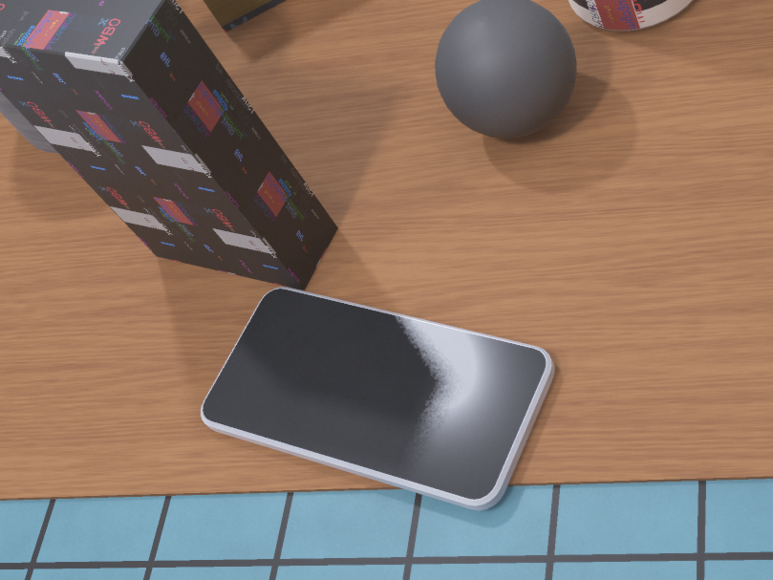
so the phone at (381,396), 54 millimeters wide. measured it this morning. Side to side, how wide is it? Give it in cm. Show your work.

True size = 5.4 cm (given)
Answer: 5.4 cm
